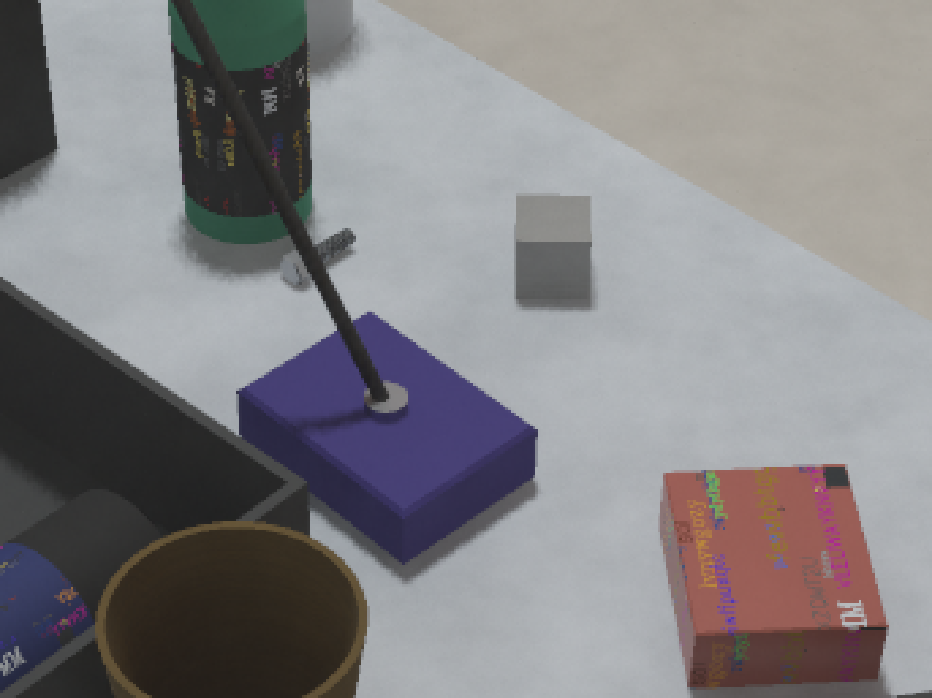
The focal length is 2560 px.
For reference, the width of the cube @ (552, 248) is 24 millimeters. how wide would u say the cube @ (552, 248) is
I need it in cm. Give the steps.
Physical span ~ 2.4 cm (as stated)
There's nothing to calculate: the width is 2.4 cm.
